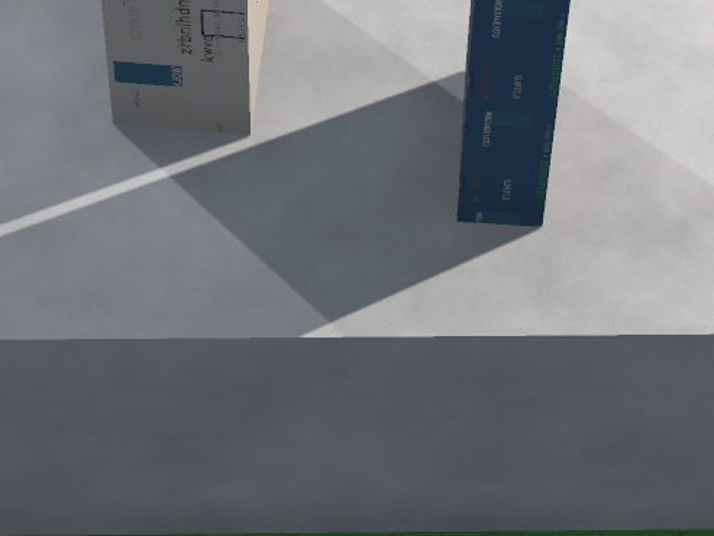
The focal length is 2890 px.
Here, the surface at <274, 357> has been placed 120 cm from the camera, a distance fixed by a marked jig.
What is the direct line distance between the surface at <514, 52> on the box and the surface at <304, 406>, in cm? roughly 20.2 cm
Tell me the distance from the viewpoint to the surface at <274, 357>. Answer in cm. 120 cm
